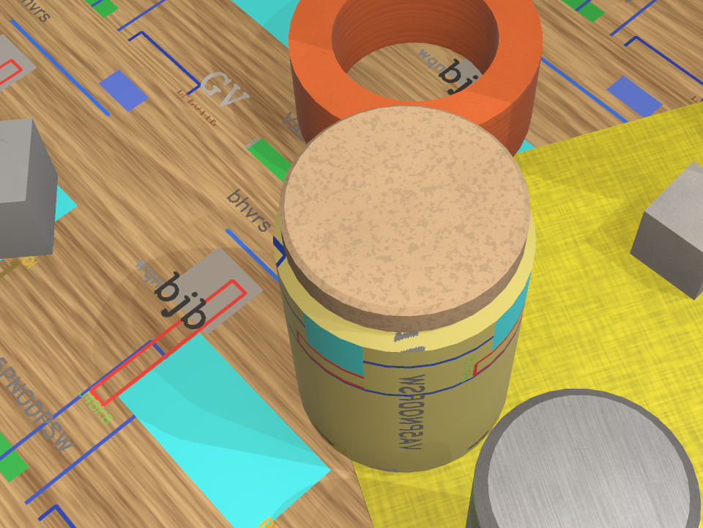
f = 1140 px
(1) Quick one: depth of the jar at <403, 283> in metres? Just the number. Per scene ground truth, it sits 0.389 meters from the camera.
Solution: 0.389
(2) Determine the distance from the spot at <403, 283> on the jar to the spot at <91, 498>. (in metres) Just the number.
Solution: 0.207
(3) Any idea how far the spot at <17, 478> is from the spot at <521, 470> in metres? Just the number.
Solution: 0.257
